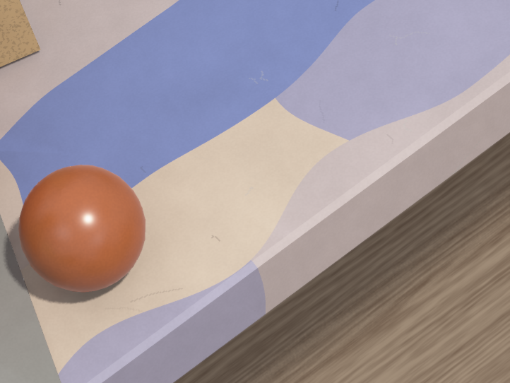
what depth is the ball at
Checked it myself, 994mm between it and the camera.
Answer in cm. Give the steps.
Distance from the camera ≈ 99.4 cm (from the question)
So the depth is 99.4 cm.
